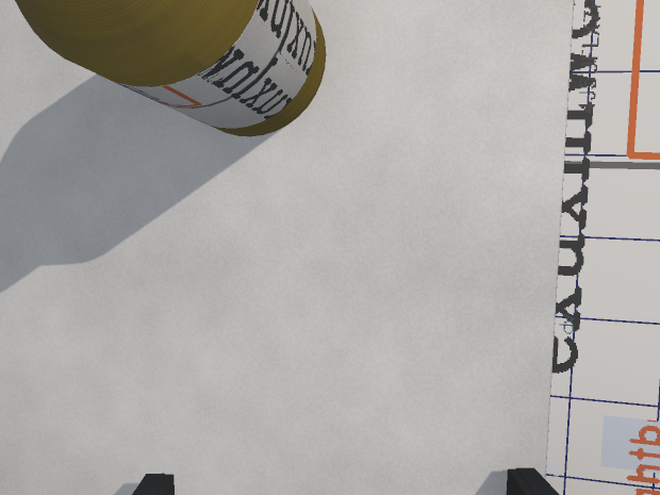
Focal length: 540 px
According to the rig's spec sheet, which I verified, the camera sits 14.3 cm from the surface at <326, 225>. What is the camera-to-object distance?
14.3 cm
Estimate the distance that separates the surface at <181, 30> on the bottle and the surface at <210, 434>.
around 11.1 cm
